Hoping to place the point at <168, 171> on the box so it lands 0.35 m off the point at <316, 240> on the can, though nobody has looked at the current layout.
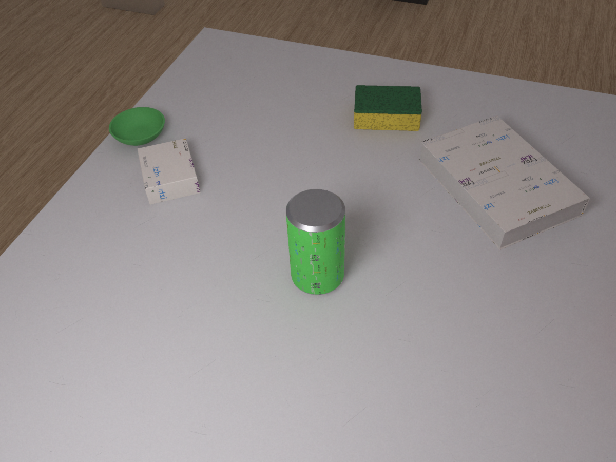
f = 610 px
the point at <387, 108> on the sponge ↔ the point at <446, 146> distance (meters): 0.116
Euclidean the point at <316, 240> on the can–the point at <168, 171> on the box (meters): 0.295
